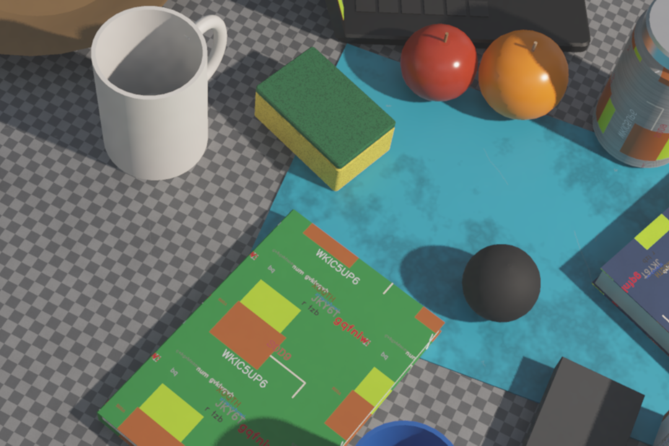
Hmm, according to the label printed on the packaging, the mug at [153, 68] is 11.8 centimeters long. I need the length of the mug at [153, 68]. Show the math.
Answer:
Actual size = 11.8 cm (from the question)
There's nothing to calculate: the length is 11.8 cm.
